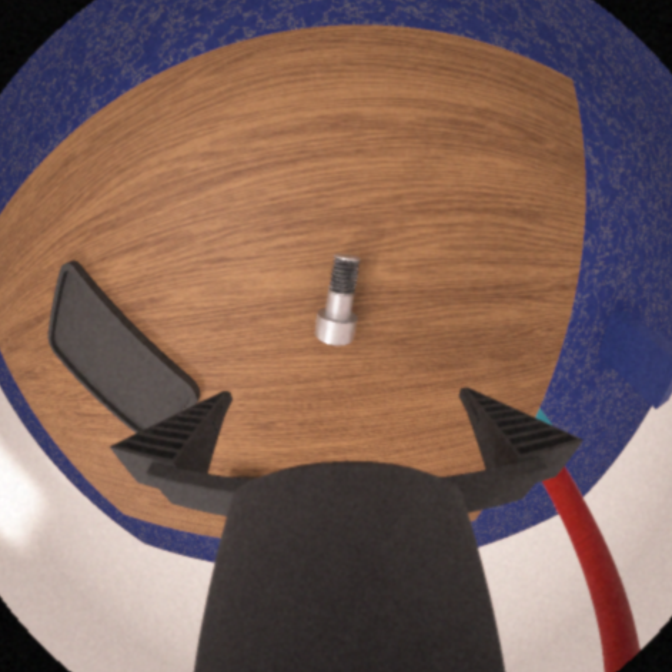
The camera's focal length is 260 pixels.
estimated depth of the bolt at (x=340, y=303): 19 centimeters
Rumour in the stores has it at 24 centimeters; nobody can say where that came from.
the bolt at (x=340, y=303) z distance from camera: 19 centimeters
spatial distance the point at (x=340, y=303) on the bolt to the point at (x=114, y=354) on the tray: 26 centimeters
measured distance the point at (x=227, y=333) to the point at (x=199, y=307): 3 centimeters
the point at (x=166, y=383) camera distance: 24 centimeters
